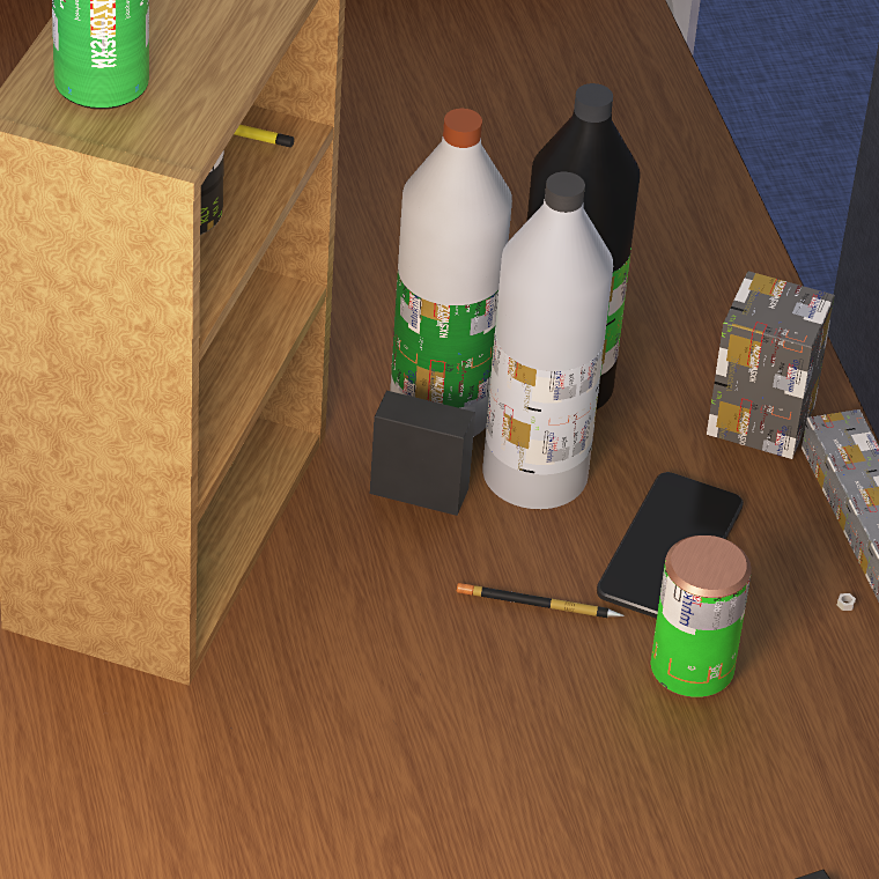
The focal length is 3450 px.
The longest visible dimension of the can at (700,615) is 0.13 metres.
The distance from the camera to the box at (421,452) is 2.8 metres.
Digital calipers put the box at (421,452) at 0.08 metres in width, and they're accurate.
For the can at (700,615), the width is 0.06 metres.
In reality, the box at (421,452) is 0.08 metres wide.
